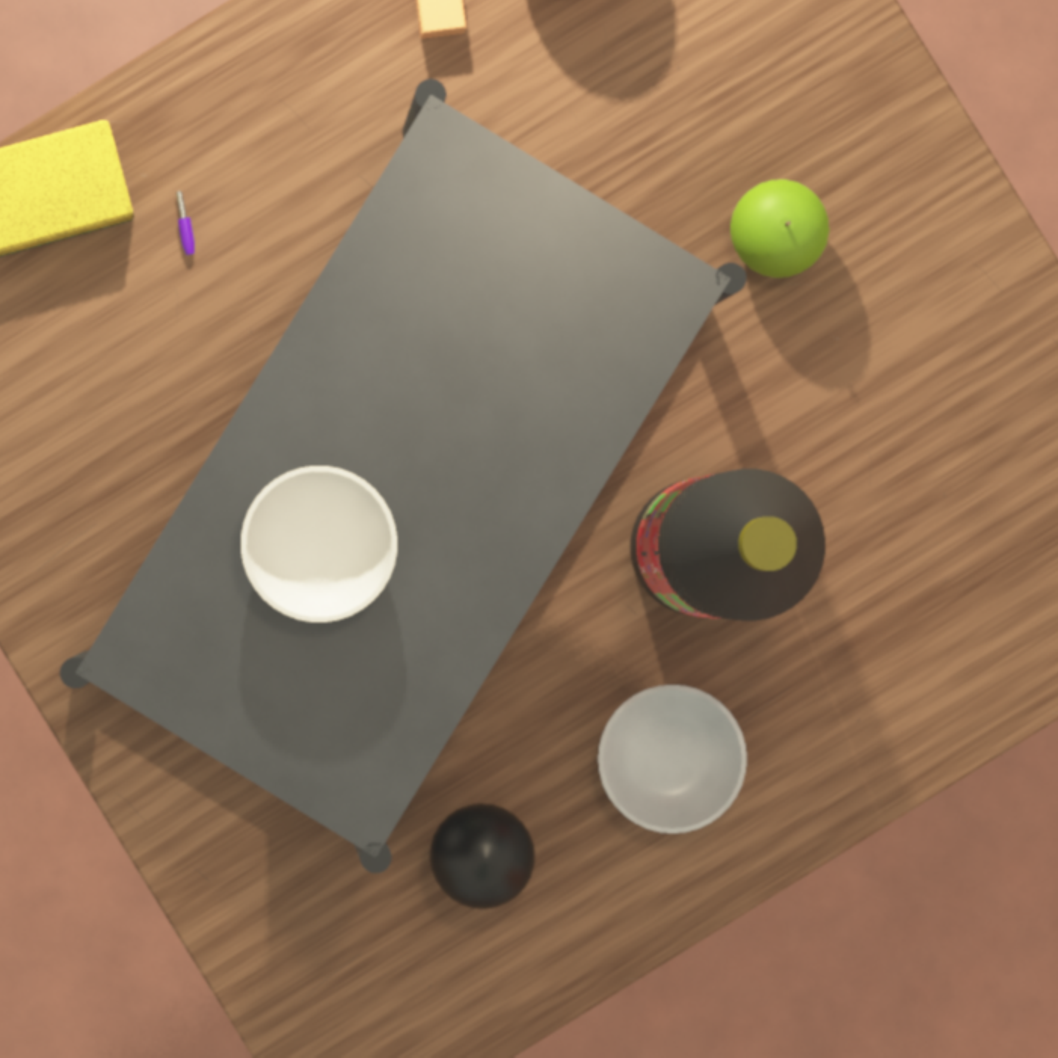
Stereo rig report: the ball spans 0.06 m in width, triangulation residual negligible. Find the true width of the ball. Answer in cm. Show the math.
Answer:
Actual size ≈ 6.0 cm, as given
There's nothing to calculate: the width is 6.0 cm.
